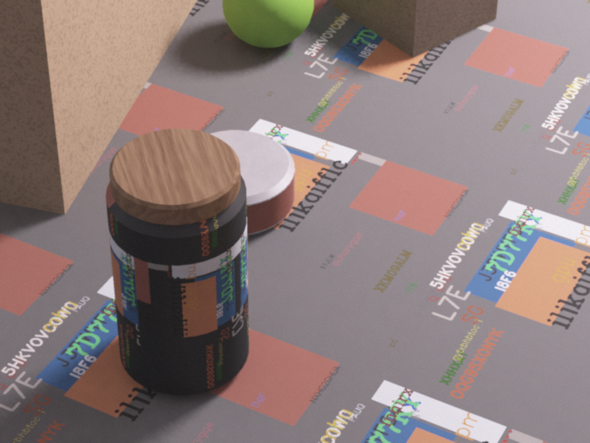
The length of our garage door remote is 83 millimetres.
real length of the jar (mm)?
166 millimetres
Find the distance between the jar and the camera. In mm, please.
913 millimetres
